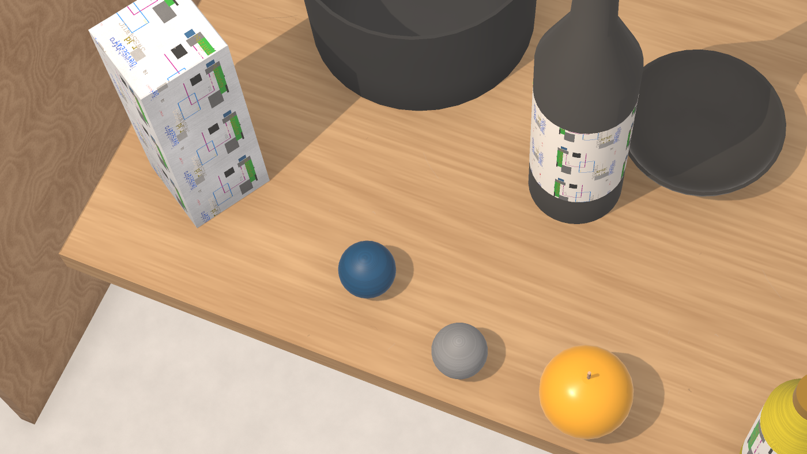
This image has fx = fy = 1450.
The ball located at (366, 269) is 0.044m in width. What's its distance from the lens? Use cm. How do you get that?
Actual span = 4.4 cm, as given
Edges: (338, 269), (395, 269)
Span in the image = 395 − 338 = 57 px
Depth = focal length × actual span ÷ span in the image = 1450 × 4.4 ÷ 57 = 111.9 cm
